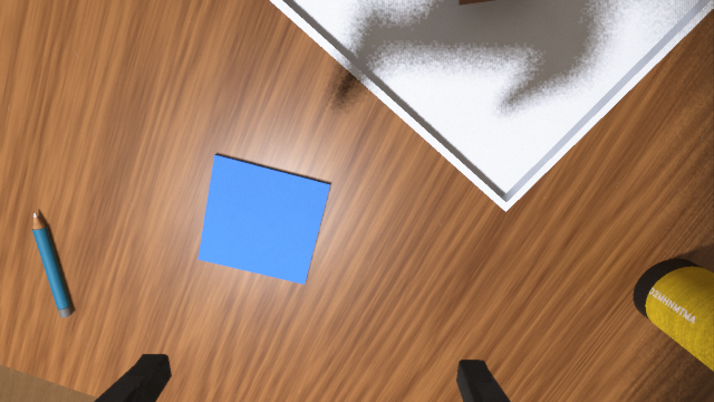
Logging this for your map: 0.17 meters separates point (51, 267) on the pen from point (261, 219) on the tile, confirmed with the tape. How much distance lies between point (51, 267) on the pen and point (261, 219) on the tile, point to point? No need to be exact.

I get 0.17 meters.

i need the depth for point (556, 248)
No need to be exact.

It's 0.3 meters away.

